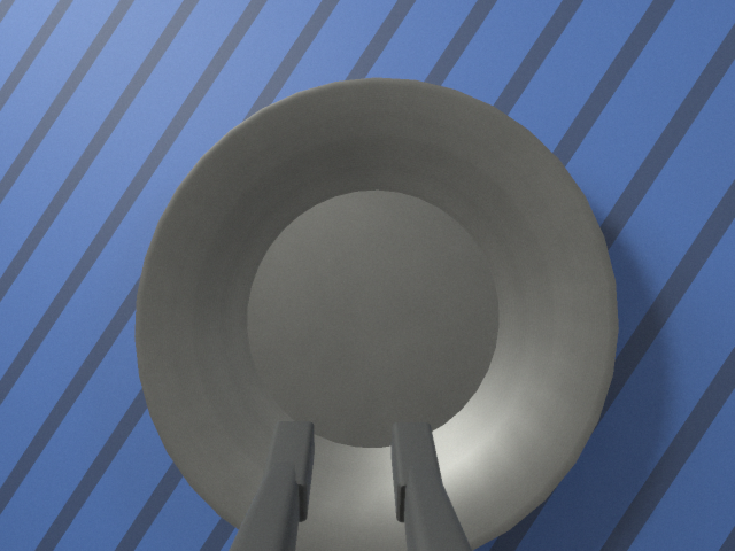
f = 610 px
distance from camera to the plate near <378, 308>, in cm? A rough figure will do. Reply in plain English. The camera is separated from the plate near <378, 308> by 24 centimeters.
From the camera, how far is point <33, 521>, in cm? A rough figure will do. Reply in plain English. Along the camera's viewing axis, point <33, 521> is 27 centimeters out.
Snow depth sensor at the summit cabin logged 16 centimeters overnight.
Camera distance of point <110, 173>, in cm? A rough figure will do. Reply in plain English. Relative to the camera, point <110, 173> sits at a depth of 28 centimeters.
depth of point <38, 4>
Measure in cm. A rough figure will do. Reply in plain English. Along the camera's viewing axis, point <38, 4> is 31 centimeters out.
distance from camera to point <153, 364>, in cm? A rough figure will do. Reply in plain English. In camera coordinates, point <153, 364> has a depth of 24 centimeters.
